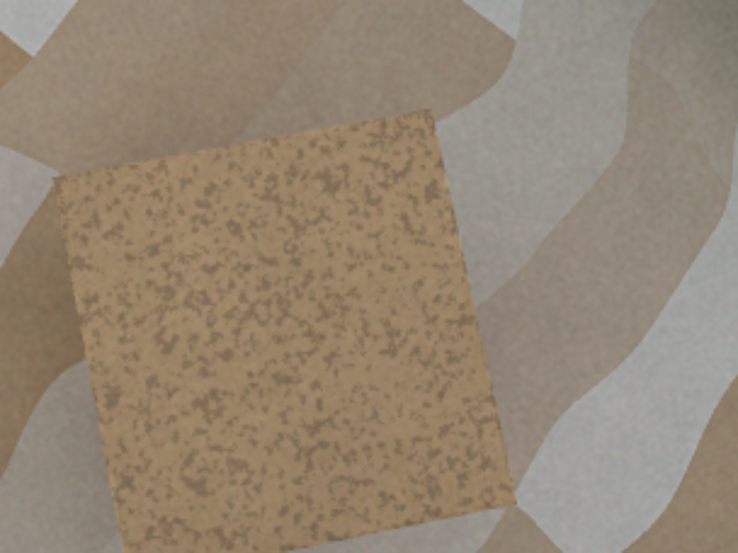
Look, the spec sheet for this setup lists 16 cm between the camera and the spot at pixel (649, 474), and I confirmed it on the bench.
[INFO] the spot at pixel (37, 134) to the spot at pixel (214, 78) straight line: 3 cm
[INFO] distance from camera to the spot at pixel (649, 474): 16 cm
